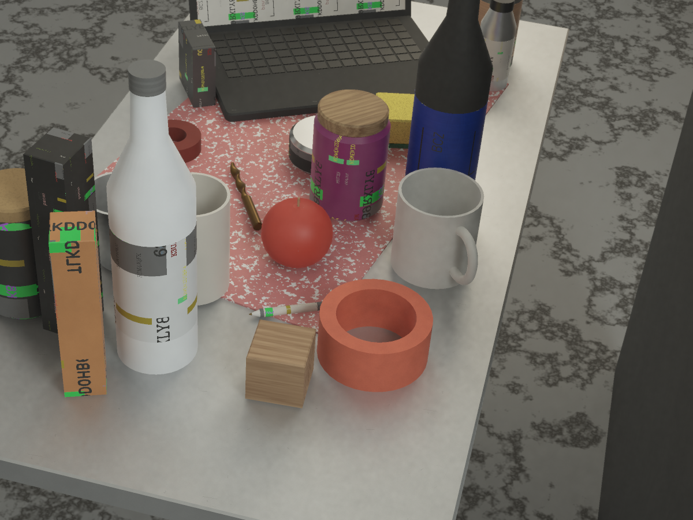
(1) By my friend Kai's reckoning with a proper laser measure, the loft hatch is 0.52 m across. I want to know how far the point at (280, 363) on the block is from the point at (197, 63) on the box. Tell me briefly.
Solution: I get 0.511 m.
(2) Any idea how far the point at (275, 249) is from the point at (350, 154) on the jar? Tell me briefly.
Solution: 0.131 m
